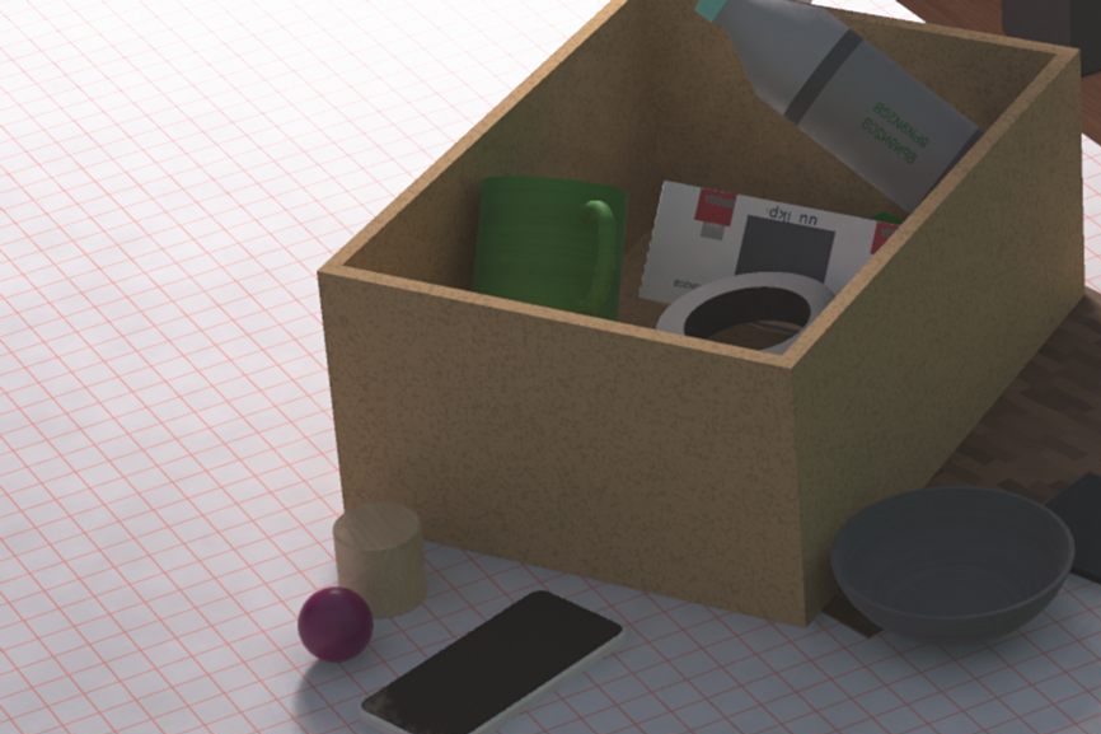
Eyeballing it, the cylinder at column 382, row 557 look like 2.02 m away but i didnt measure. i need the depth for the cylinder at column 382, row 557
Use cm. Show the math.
Physical size ≈ 4.9 cm
Edge pixels: (337, 565), (423, 555)
Apparent size = √((423 - 337)² + (565 - 555)²) = 87 px
Focal length ≈ 4960 px
Distance from the camera = focal length × physical size / apparent size = 4960 × 4.9 / 87 = 279.4 cm
